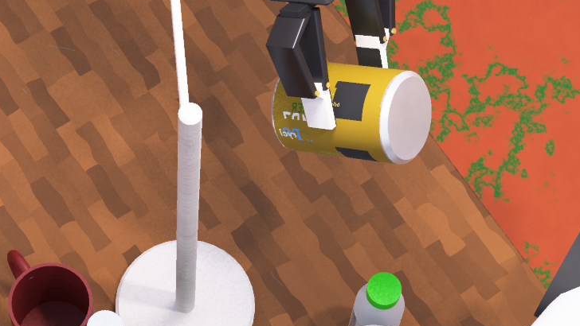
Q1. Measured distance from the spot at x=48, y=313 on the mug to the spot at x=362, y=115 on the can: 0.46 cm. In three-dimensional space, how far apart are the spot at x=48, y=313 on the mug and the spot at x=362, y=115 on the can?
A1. Roughly 0.46 m. The 0.46 cm figure must have the wrong number or unit.

